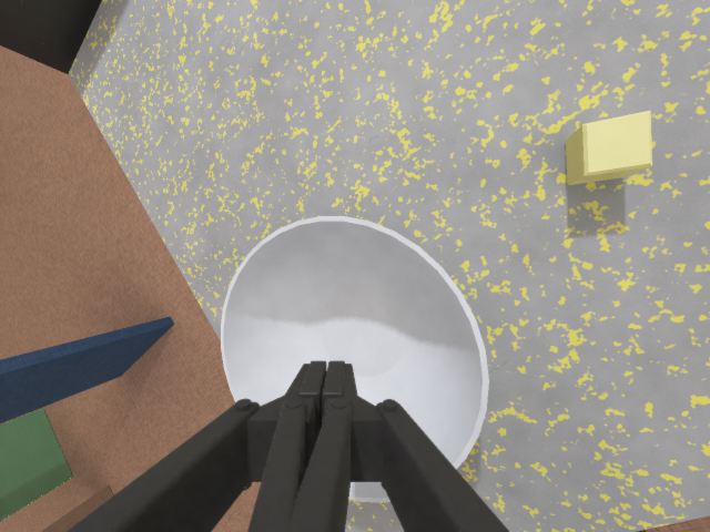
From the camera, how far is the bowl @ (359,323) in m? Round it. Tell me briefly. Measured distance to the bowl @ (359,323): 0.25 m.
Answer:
Depth: 0.25 m.
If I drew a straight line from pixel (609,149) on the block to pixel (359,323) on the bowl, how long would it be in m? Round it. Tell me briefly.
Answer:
Straight line: 0.21 m.
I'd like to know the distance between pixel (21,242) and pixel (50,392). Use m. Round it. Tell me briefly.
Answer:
1.47 m
